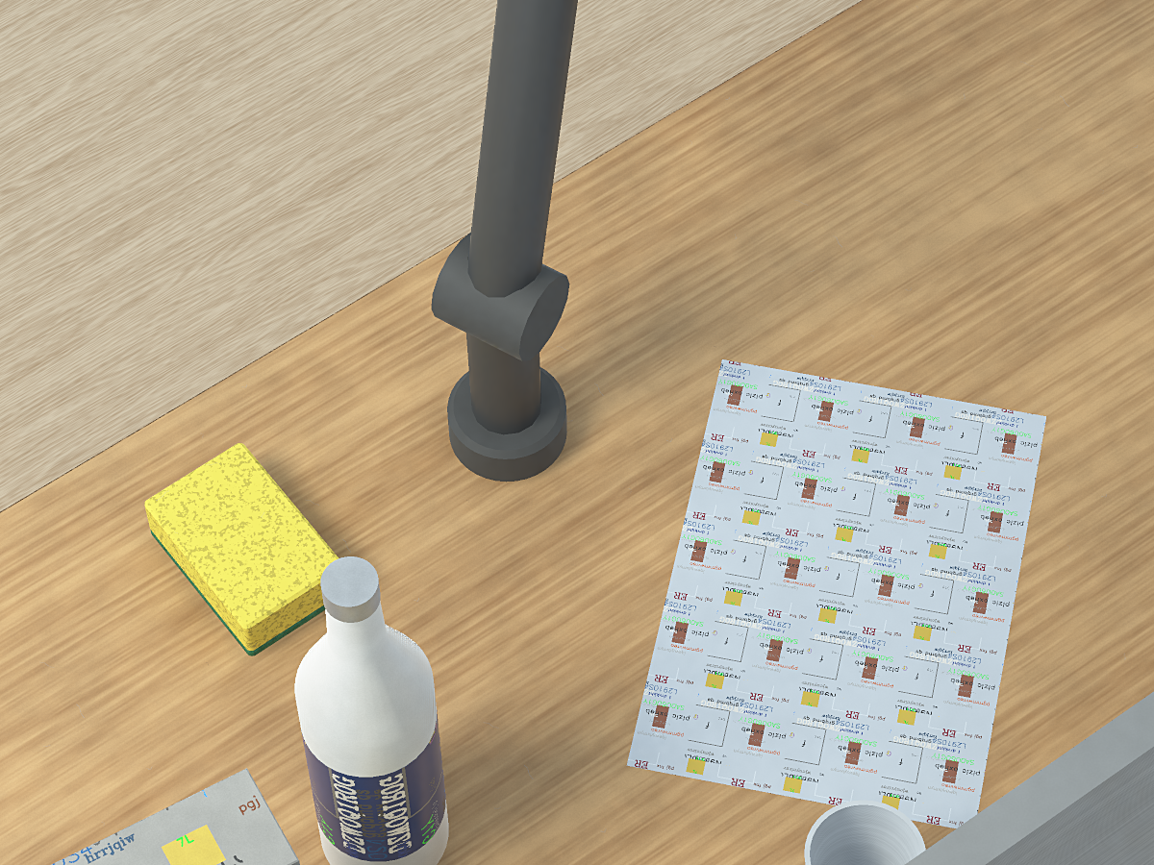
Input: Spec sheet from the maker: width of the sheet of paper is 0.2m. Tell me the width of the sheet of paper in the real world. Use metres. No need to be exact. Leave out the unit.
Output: 0.2
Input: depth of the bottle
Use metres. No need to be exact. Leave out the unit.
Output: 1.7
